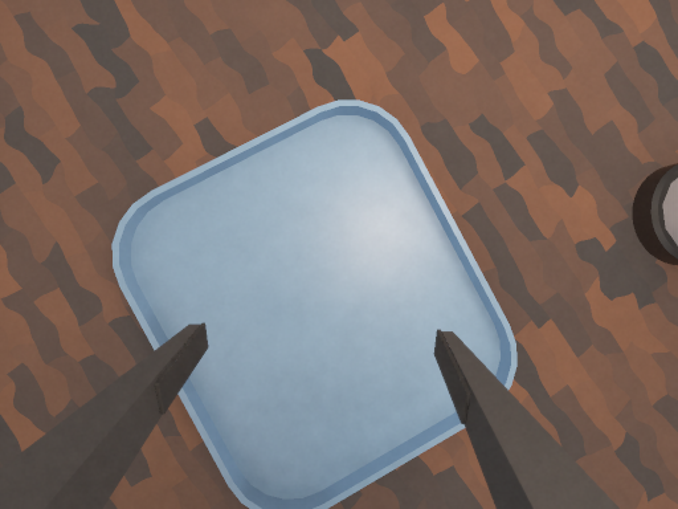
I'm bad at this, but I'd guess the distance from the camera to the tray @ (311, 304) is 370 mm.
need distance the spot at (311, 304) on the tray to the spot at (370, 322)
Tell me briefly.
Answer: About 50 mm.
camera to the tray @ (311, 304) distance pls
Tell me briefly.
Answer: About 277 mm from the camera.
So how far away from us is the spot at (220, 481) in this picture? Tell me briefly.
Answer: Somewhere near 273 mm.
